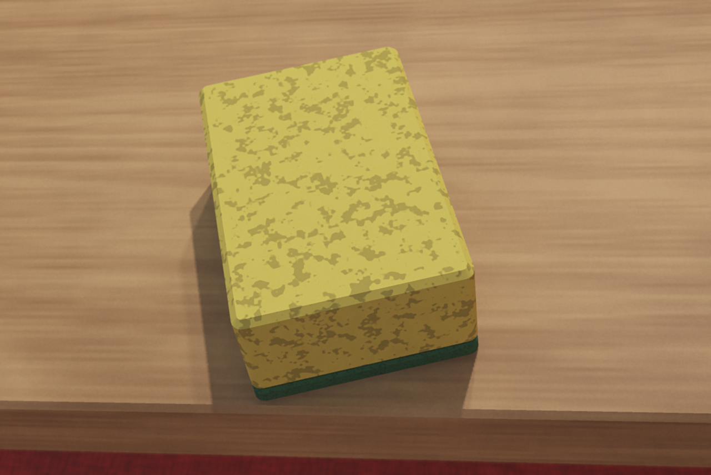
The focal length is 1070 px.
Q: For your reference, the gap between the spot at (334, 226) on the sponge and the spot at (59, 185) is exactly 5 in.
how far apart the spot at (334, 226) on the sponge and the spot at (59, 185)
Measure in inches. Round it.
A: 5 in
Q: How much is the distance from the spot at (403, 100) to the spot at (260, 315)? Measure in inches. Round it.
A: Around 4 in
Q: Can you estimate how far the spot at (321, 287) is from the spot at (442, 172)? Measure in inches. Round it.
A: Around 4 in
